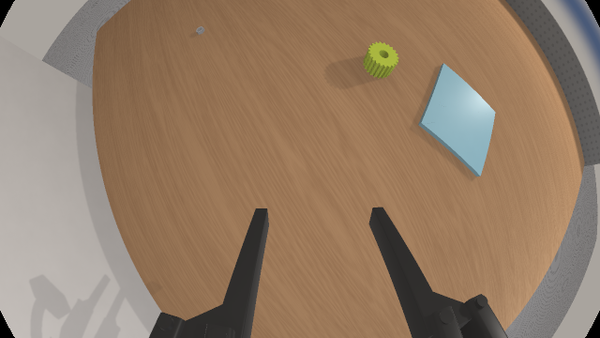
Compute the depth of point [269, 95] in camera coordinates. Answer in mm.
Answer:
189
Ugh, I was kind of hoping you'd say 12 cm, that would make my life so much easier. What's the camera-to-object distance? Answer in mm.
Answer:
189
